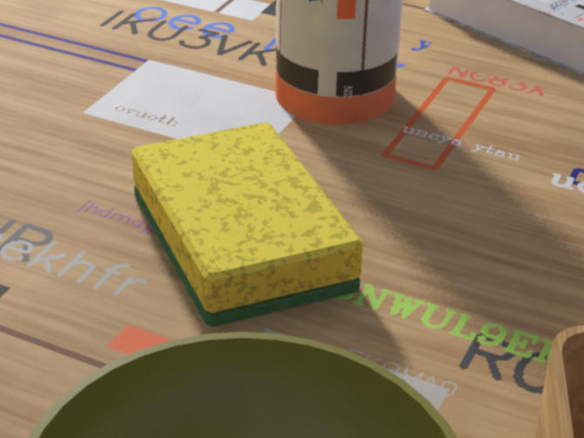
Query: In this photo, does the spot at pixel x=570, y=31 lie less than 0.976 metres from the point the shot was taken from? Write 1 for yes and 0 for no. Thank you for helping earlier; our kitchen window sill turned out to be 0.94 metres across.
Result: 1.
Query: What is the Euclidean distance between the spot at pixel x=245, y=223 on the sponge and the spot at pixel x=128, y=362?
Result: 0.105 metres.
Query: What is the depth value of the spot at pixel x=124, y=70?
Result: 0.638 metres.
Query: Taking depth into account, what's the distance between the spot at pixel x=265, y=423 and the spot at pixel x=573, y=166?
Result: 0.229 metres.
